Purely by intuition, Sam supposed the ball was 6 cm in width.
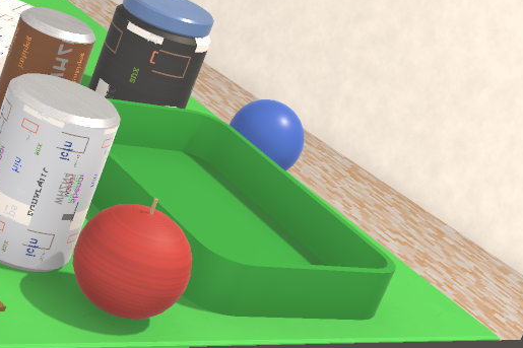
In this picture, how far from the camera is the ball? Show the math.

Actual span ≈ 6.0 cm
Endpoints: (246, 105), (301, 150)
Span in the image = √((301 − 246)² + (150 − 105)²) = 71 px
Focal length ≈ 1460 px
Distance = focal length × actual span / span in the image = 1460 × 6.0 / 71 = 123.4 cm
